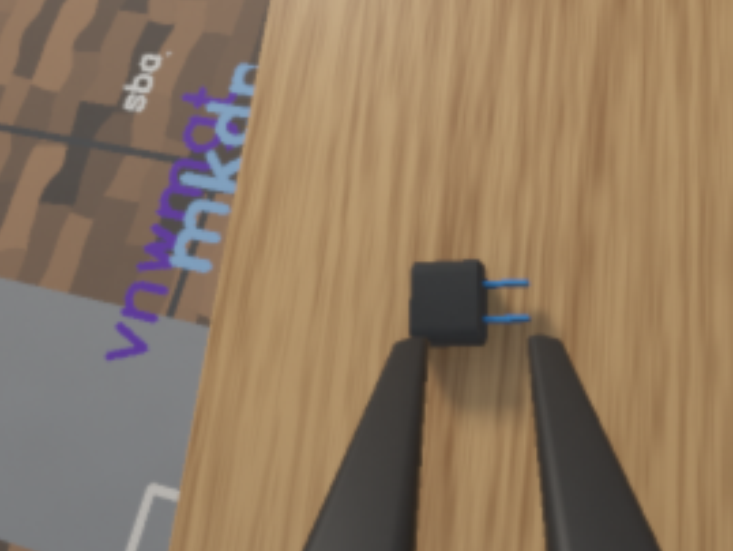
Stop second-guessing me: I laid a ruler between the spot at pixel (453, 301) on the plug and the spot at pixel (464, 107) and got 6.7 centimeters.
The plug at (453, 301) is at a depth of 20.8 centimeters.
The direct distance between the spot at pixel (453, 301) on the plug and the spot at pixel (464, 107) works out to 6.7 centimeters.
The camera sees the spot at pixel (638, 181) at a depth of 21.3 centimeters.
